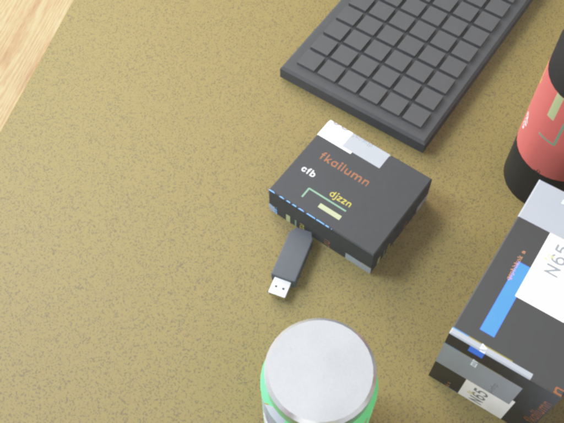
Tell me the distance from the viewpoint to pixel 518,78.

626 mm

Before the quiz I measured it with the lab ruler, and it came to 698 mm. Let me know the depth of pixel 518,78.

698 mm

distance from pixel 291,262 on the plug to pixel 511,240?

165 mm

